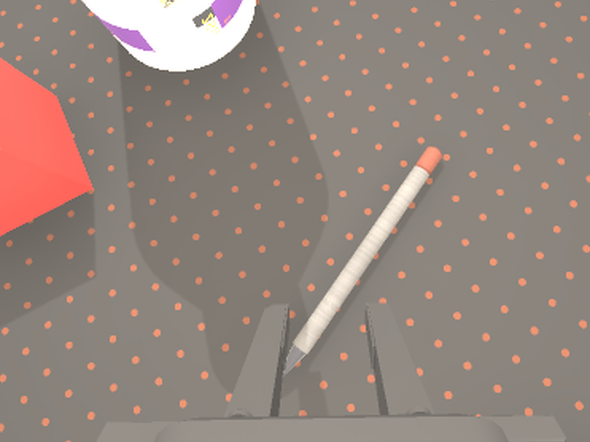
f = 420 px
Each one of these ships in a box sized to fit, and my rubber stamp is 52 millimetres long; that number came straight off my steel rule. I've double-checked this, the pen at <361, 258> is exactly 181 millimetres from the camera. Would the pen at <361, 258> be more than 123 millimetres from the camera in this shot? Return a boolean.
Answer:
true
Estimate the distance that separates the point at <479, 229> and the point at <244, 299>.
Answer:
Straight line: 110 millimetres.
